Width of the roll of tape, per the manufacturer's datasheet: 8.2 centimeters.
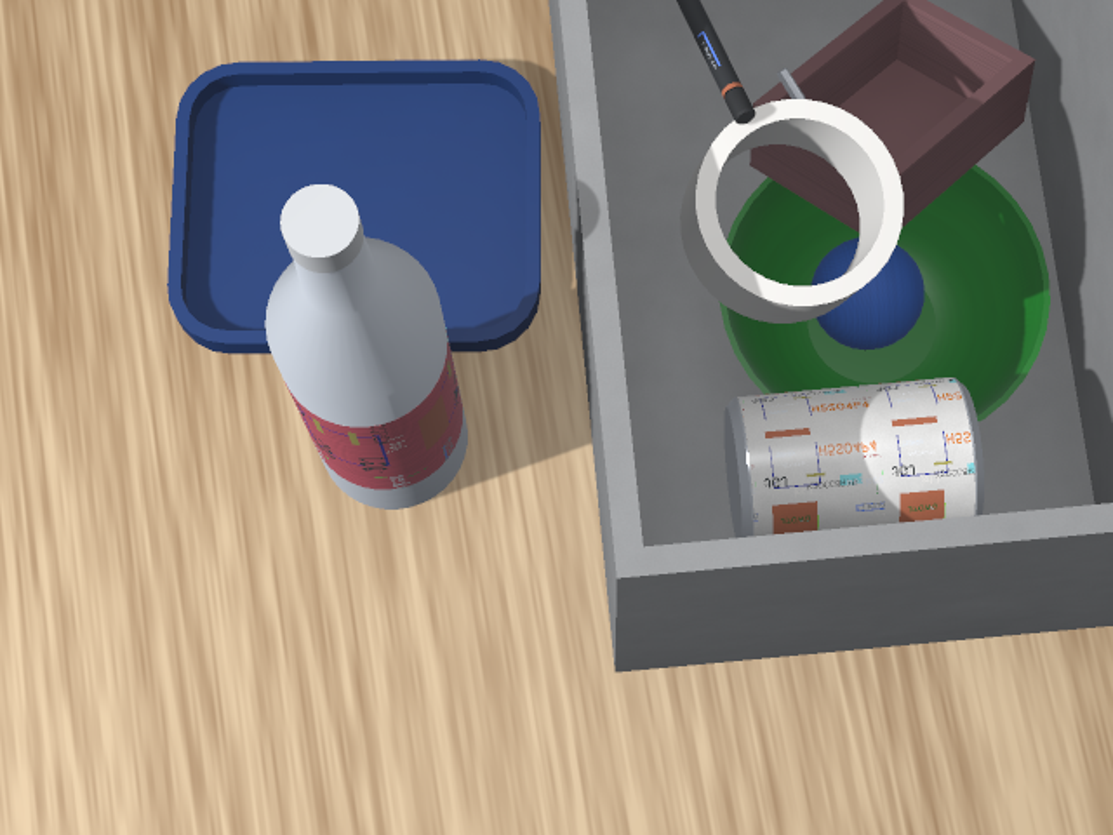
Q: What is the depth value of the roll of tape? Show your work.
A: Physical span = 8.2 cm (as stated)
Opposite edges: (703, 282), (877, 137)
Apparent span = sqrt((877 - 703)^2 + (282 - 137)^2) = 226 px
Focal length ≈ 2190 px
Distance = focal length * physical span / apparent span = 2190 * 8.2 / 226 = 79.5 cm
